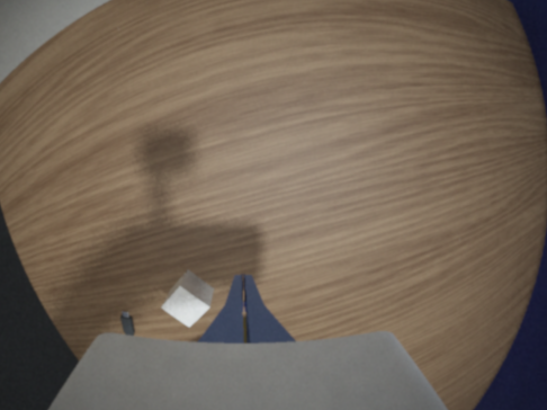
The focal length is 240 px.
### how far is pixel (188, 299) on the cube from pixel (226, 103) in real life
16.1 cm.

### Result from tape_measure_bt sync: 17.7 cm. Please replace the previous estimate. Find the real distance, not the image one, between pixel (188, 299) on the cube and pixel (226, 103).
17.7 cm.

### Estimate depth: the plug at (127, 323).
22.3 cm.

